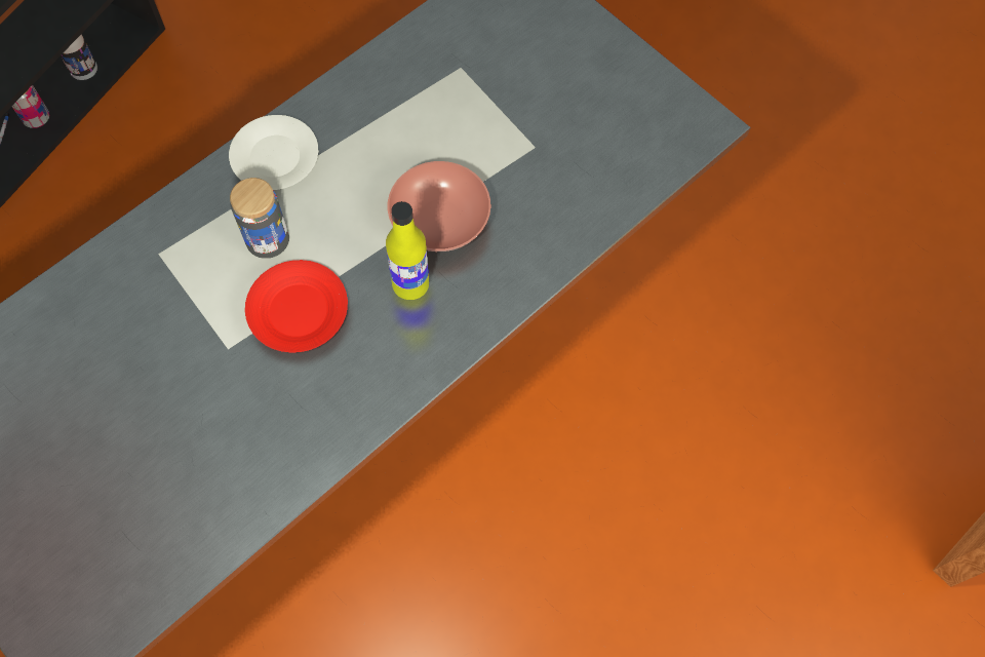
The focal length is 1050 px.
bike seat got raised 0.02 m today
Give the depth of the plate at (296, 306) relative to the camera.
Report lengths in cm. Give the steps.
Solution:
True size ≈ 16.0 cm
Edge pixels: (245, 305), (347, 305)
Size in the image = 347 - 245 = 102 px
Depth = focal length × true size / size in the image = 1050 × 16.0 / 102 = 164.7 cm
